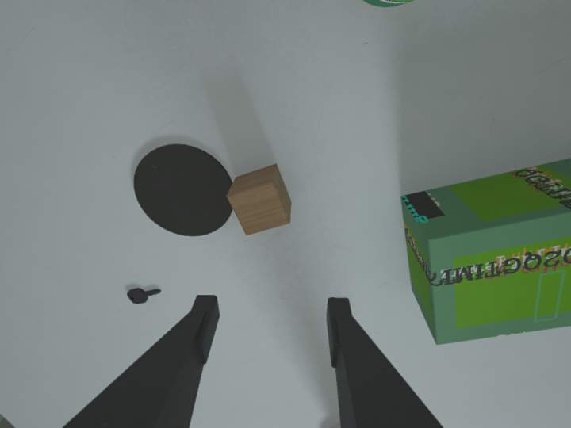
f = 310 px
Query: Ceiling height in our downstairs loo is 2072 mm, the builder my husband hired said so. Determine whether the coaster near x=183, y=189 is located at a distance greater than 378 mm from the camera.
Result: no
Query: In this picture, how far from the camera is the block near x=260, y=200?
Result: Looks like 235 mm.
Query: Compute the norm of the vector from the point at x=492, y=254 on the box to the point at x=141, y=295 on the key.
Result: Just about 331 mm.
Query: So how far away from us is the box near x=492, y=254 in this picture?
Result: Its depth is about 216 mm.
